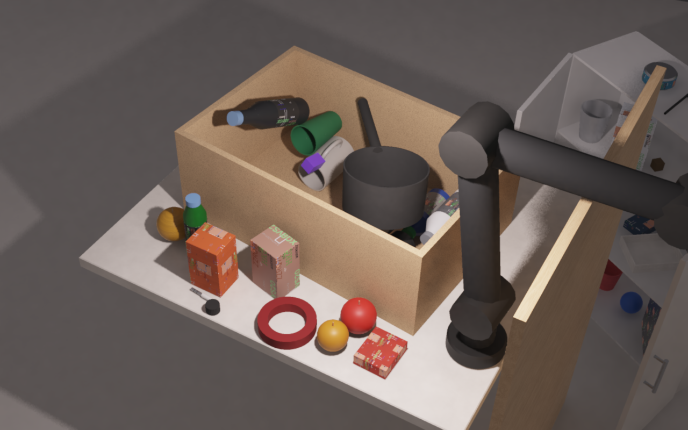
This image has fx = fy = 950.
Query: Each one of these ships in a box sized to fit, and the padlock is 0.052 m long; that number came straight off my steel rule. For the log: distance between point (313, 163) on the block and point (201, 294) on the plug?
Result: 0.38 m
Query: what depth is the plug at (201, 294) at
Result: 1.91 m
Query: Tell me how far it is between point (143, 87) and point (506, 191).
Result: 2.13 m
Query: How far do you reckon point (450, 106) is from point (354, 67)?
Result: 0.44 m
